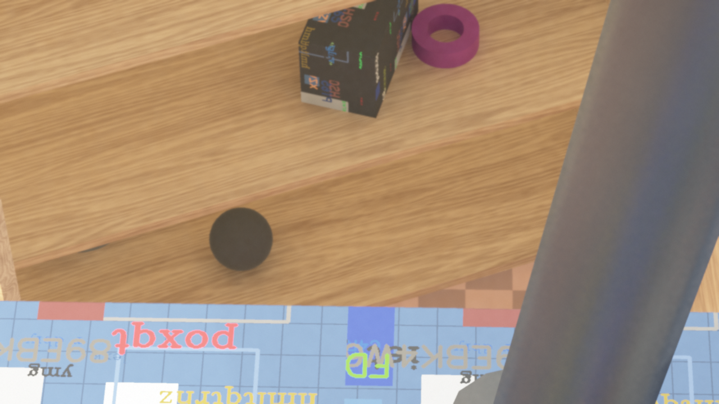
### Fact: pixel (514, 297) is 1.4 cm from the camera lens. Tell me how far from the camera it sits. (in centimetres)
About 239.2 cm, going by the photo. Is 1.4 cm a typo?

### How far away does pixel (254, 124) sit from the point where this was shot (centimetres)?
The depth is 224.3 cm.

